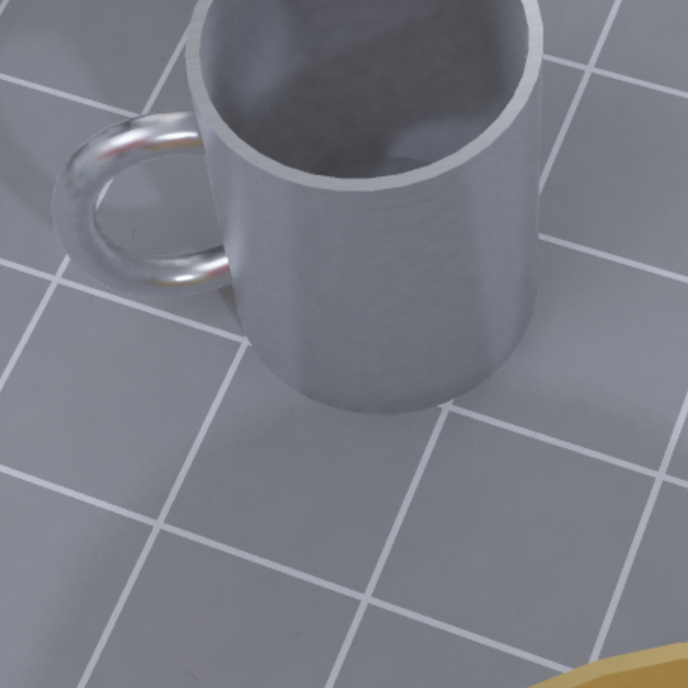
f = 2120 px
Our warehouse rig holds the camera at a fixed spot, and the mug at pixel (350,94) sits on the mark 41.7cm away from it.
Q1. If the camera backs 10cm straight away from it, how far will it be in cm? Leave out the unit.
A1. 51.7

